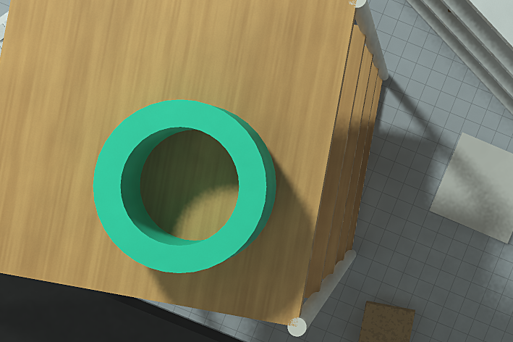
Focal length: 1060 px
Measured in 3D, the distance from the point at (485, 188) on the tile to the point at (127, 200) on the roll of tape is 698 millimeters.
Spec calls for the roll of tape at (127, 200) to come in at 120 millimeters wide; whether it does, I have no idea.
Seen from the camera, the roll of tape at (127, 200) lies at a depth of 693 millimeters.
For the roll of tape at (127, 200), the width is 114 millimeters.
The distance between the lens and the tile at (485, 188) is 1334 millimeters.
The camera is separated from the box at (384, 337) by 1316 millimeters.
